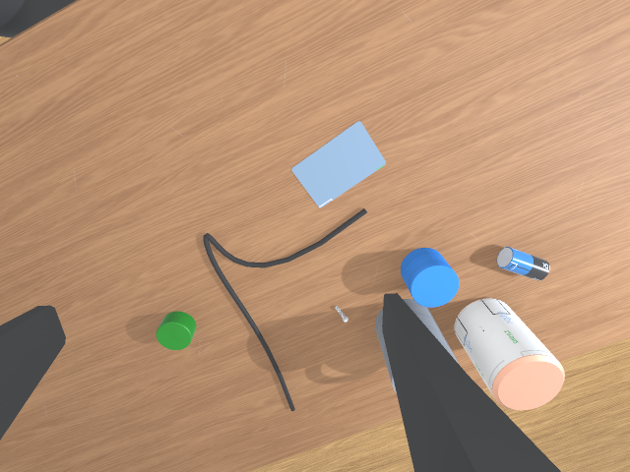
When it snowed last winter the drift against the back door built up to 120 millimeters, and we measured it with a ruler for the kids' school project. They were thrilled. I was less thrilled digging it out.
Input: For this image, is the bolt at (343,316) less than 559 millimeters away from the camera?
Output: yep
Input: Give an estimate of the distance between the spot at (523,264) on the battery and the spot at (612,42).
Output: That's roughly 230 millimeters.
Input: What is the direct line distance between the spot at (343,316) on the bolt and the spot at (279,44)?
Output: About 308 millimeters apart.
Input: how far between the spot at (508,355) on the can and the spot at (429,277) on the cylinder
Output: Somewhere around 108 millimeters.
